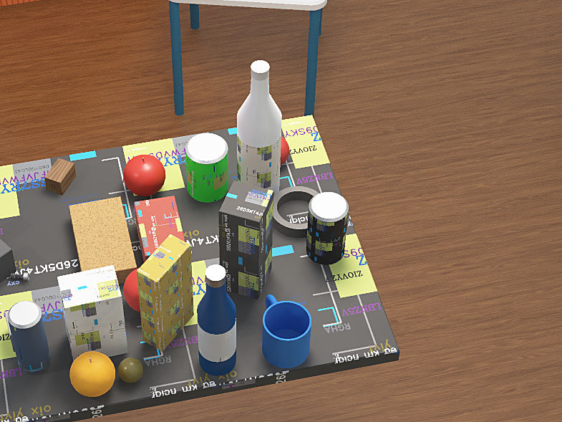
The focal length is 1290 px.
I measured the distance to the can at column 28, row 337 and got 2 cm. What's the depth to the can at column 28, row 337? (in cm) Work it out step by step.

2 cm can't be right, so I'll go by the picture.
Actual size ≈ 5.0 cm
Edges: (13, 340), (45, 334)
Size in pixels = √((45 − 13)² + (340 − 334)²) = 33 px
Distance = focal length × actual size ÷ size in pixels = 1290 × 5.0 ÷ 33 = 195.5 cm
